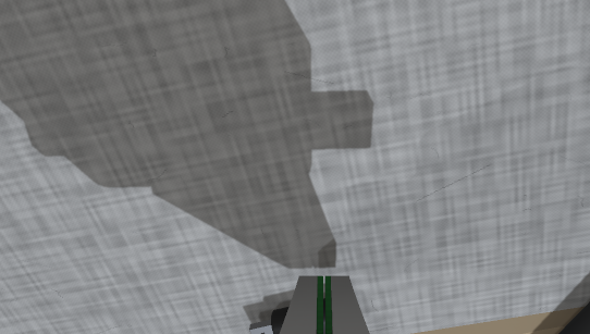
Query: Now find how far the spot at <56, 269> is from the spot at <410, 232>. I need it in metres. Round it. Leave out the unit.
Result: 0.13
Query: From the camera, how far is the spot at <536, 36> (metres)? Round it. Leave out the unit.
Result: 0.12
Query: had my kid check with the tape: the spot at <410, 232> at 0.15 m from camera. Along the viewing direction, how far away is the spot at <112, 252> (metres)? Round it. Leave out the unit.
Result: 0.16
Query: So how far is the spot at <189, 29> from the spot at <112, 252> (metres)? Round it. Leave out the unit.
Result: 0.08
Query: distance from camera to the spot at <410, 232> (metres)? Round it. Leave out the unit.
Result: 0.15
